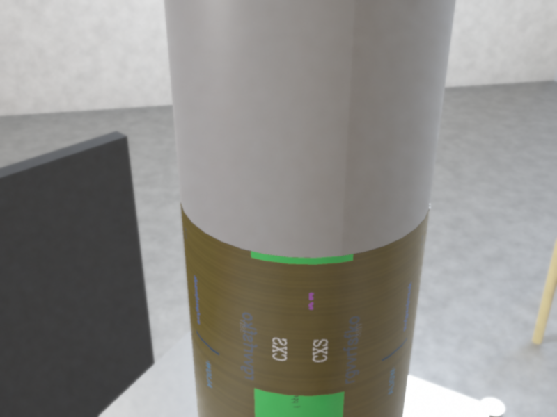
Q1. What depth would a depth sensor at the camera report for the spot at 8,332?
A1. roughly 0.676m

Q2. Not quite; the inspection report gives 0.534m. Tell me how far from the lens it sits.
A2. 0.534m

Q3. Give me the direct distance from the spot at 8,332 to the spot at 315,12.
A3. roughly 0.482m

